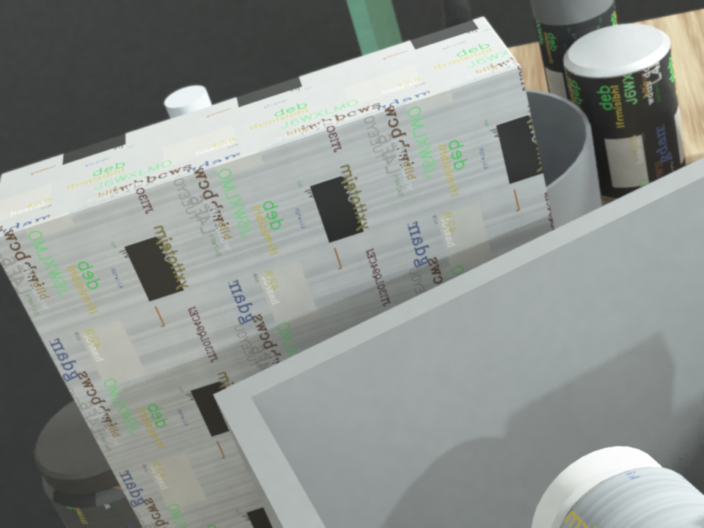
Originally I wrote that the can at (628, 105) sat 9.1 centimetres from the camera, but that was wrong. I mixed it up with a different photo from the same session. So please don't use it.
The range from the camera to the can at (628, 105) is 81.1 centimetres.
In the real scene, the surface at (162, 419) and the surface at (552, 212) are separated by 32 centimetres, point to point.
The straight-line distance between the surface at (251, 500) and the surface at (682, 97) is 57.3 centimetres.
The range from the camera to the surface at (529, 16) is 328.1 centimetres.
